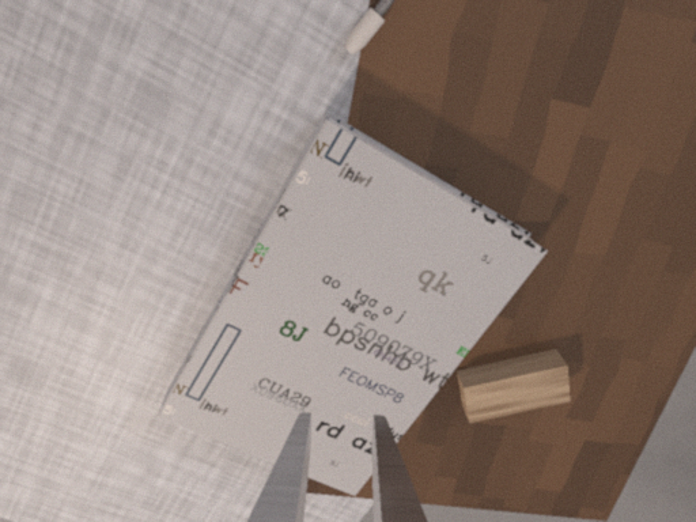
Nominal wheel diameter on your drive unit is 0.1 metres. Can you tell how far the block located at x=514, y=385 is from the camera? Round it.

About 0.36 metres.

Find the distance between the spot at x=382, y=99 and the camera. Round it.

About 0.3 metres.

